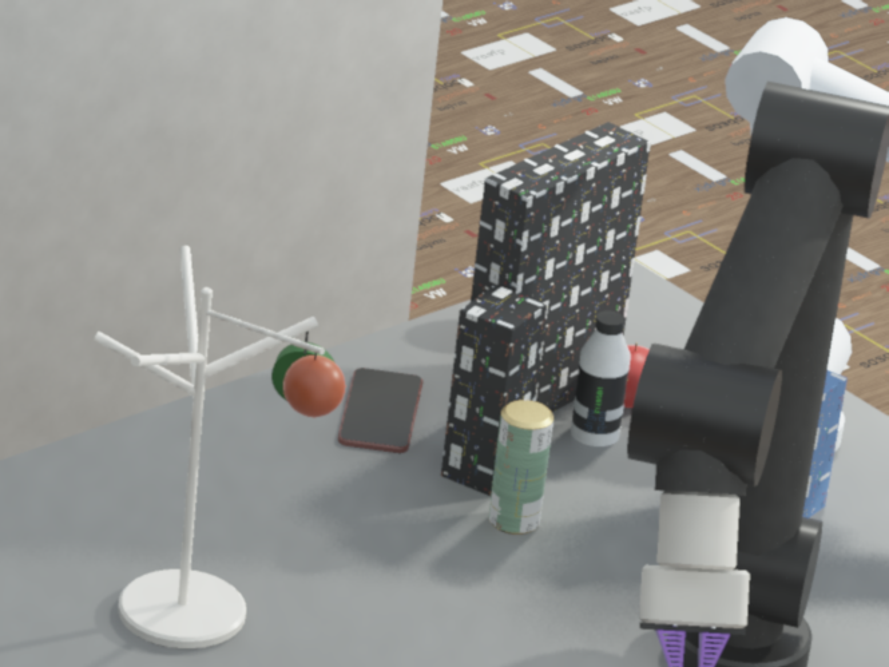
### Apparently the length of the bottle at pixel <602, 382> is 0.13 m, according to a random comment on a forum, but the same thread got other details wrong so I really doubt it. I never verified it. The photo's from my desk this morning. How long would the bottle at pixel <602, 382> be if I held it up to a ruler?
0.15 m

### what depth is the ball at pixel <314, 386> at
3.66 m

